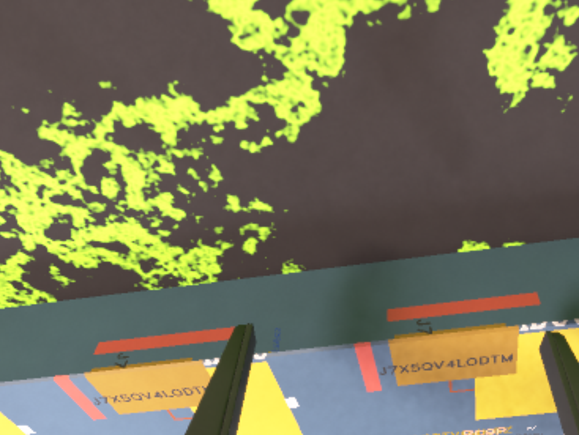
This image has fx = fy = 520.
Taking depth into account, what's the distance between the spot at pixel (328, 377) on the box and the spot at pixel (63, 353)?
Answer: Around 0.08 meters.
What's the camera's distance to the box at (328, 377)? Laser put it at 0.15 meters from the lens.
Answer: 0.15 meters.
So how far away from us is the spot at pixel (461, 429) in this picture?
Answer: Around 0.164 meters.
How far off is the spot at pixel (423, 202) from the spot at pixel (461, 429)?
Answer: Around 0.079 meters.
